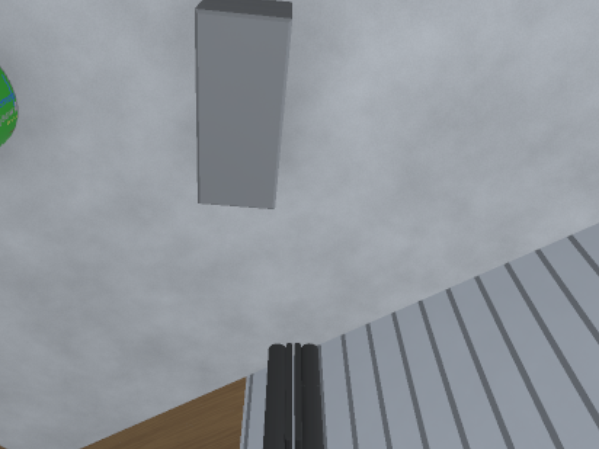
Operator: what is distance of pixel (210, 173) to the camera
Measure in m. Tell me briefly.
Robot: Around 0.226 metres.
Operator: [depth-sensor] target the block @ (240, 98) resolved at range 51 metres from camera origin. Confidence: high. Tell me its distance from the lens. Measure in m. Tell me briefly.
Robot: Roughly 0.202 metres. The 51 metres figure must have the wrong number or unit.
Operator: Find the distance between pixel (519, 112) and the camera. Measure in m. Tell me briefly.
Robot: Pixel (519, 112) sits about 0.249 metres away.
